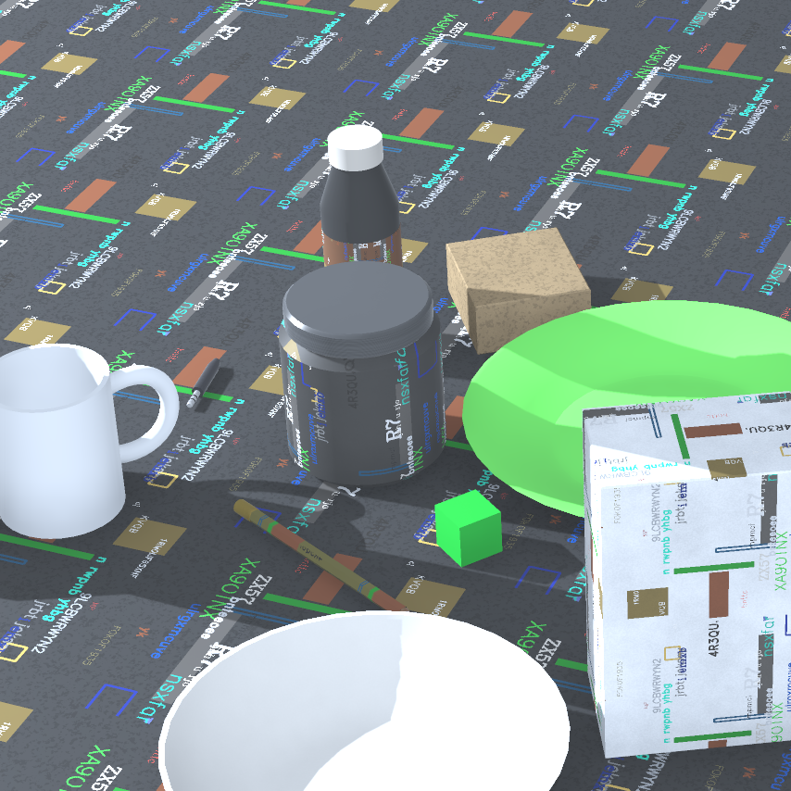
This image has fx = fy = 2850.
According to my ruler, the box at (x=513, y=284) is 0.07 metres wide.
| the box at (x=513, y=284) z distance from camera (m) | 1.56 |
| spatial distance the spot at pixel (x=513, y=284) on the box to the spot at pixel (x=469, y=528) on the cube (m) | 0.22 |
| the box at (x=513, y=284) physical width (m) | 0.07 |
